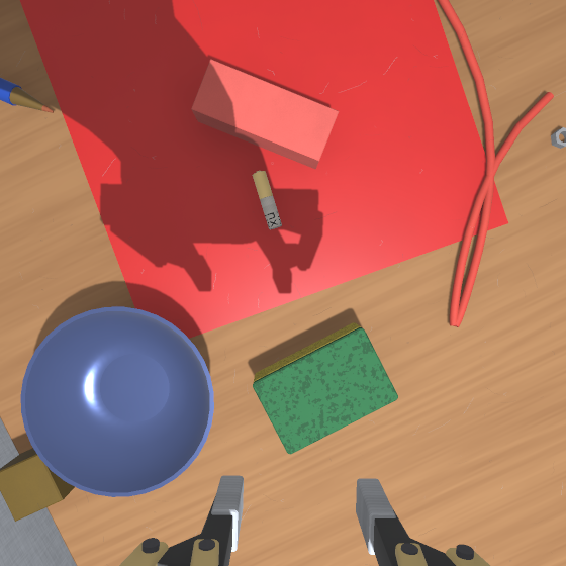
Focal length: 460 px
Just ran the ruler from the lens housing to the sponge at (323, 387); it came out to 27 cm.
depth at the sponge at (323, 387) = 27 cm.
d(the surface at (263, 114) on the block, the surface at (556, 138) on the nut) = 18 cm.
